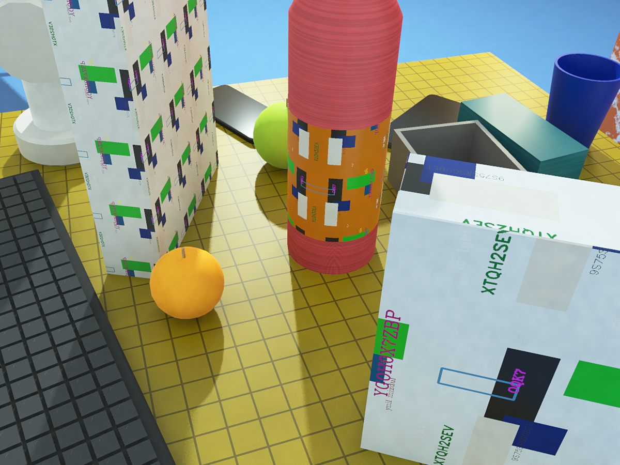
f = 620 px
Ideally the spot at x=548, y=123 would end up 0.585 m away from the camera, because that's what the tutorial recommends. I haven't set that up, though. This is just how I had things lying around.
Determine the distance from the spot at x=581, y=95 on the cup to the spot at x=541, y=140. ~0.105 m.
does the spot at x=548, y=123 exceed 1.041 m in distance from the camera No.
